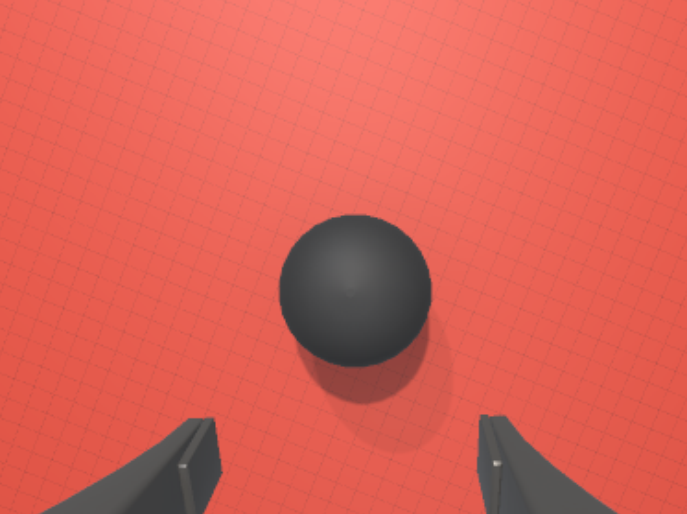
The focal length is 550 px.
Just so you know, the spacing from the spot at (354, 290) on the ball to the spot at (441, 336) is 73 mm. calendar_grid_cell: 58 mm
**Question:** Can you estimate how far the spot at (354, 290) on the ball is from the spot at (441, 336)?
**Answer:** 73 mm

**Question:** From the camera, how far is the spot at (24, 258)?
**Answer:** around 261 mm

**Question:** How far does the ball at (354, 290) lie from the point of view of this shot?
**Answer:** around 187 mm

